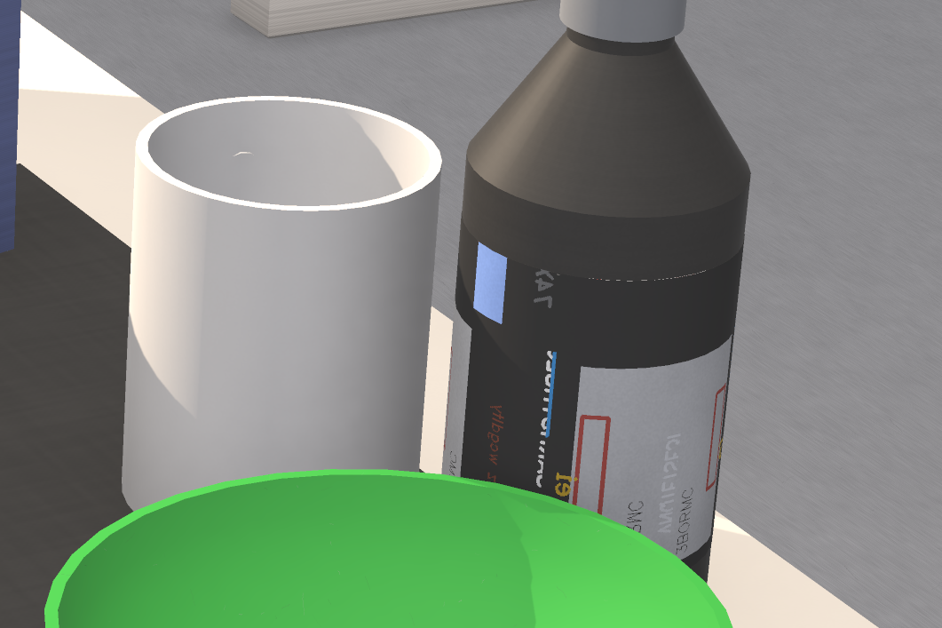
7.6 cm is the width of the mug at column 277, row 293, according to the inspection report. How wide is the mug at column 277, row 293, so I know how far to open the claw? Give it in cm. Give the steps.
Actual size ≈ 7.6 cm, as given
Answer: 7.6 cm
